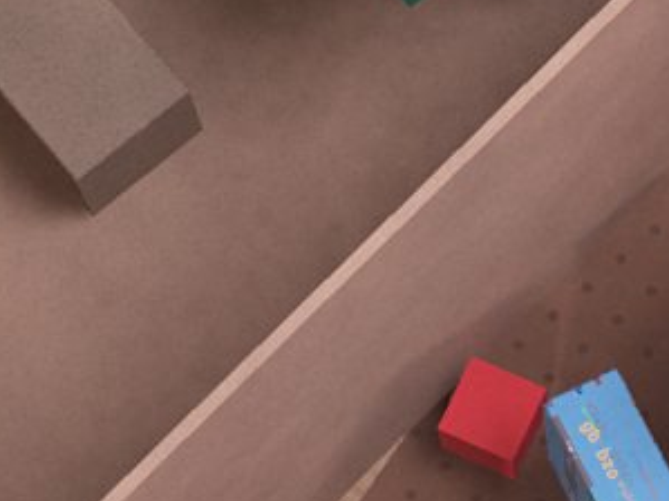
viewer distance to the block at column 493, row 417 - 50.8 inches.
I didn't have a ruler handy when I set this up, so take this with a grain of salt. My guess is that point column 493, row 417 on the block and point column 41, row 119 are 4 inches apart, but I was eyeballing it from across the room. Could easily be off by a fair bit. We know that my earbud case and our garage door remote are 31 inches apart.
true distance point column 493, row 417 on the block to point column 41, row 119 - 7.8 inches.
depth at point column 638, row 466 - 48.2 inches.
